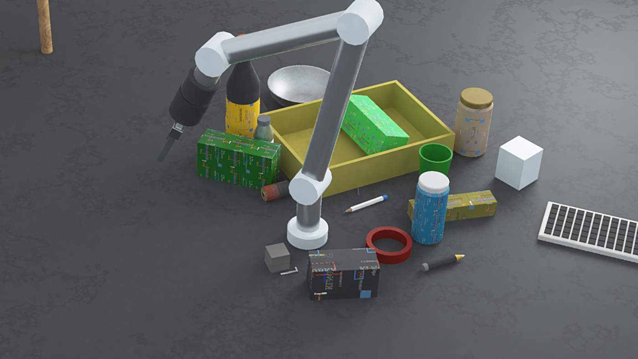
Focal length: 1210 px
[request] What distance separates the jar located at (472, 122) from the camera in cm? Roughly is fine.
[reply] Roughly 278 cm.
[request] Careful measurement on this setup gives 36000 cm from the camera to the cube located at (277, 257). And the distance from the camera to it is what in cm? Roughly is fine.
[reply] Roughly 245 cm. The 36000 cm figure must have the wrong number or unit.
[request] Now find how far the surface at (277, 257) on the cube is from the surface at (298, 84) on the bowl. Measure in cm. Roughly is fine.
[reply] Roughly 71 cm.
